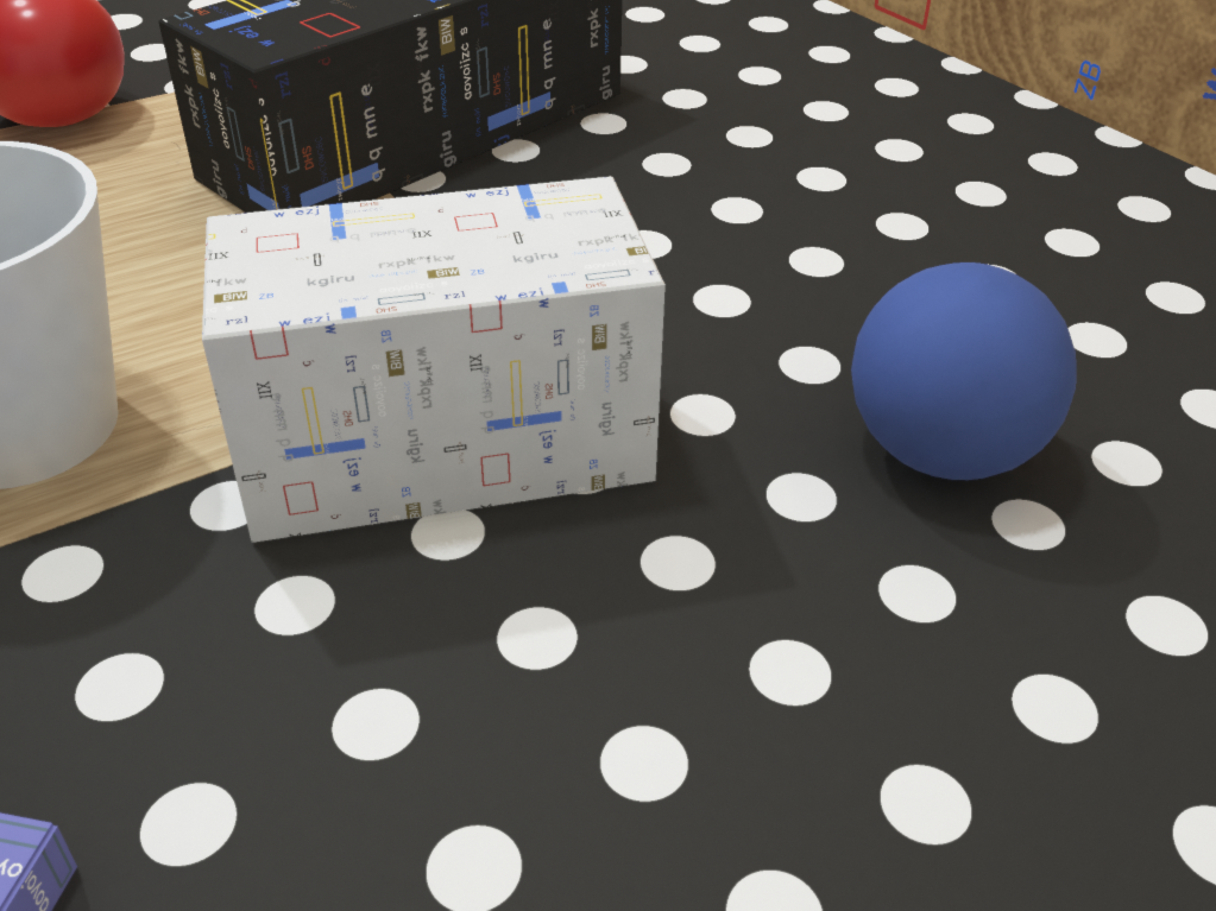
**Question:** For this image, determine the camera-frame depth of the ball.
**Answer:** 14in

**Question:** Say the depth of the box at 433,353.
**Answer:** 13in

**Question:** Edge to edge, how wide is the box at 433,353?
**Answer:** 5in

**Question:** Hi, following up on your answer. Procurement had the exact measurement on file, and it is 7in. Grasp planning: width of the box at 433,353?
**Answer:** 7in

